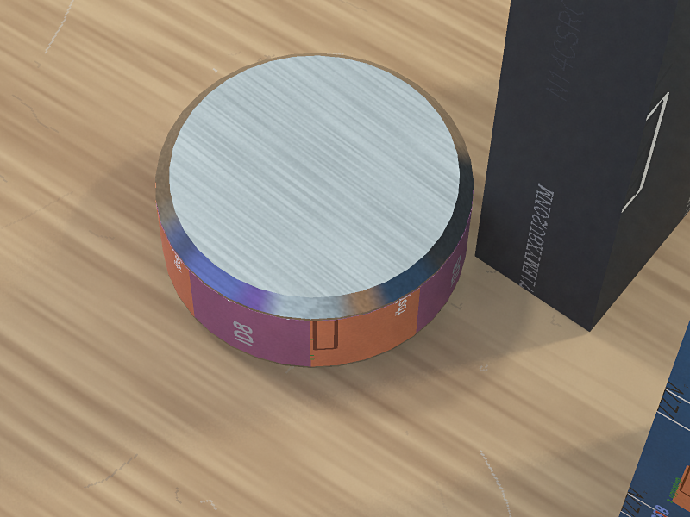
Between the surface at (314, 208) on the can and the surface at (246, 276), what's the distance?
27 millimeters.
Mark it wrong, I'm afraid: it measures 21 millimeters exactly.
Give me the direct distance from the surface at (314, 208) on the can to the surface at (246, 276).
21 millimeters.
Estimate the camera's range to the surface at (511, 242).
380 millimeters.
